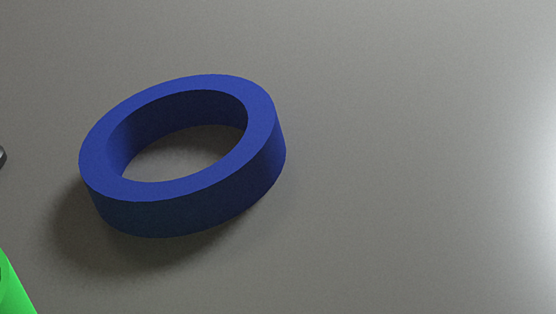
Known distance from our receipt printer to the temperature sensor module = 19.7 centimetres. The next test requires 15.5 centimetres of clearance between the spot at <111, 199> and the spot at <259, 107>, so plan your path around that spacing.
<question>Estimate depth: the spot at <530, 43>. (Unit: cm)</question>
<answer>57.1 centimetres</answer>
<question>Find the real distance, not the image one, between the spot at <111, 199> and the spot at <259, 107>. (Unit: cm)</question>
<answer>8.9 centimetres</answer>
